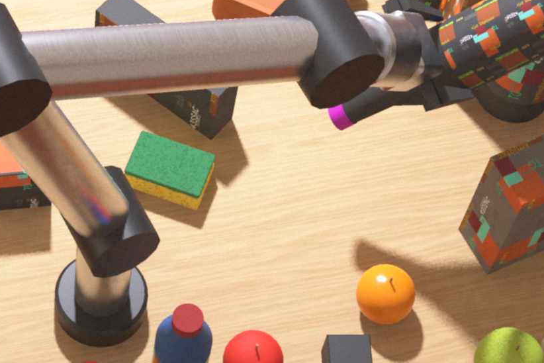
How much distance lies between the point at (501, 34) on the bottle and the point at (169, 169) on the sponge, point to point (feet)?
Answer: 1.3
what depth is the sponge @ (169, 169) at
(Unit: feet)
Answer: 6.1
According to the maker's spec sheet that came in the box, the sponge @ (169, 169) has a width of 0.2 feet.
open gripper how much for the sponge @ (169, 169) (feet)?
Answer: 0.2
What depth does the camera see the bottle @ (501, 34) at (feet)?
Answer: 5.4
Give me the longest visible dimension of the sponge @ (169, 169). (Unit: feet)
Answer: 0.3
